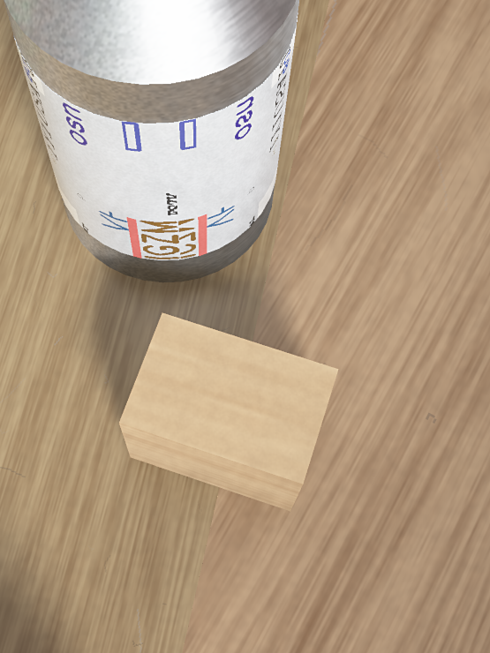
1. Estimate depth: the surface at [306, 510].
About 0.244 m.
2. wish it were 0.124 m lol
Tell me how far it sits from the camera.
About 0.244 m.
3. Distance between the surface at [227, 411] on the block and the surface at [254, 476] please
About 0.017 m.
